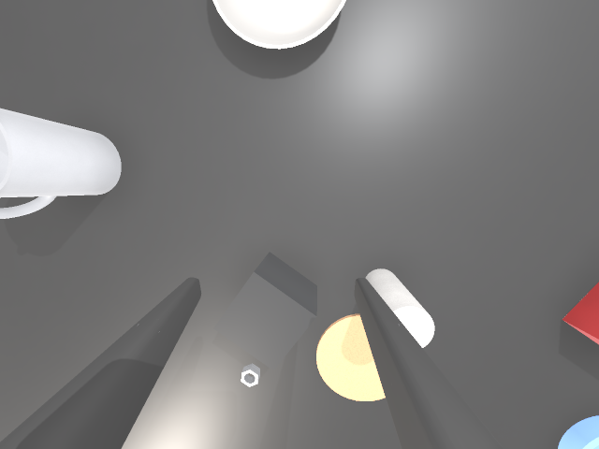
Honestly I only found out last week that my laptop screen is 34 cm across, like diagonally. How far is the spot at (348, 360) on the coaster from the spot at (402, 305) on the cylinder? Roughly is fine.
roughly 13 cm
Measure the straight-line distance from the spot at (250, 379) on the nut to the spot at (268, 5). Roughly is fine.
The distance is about 38 cm.
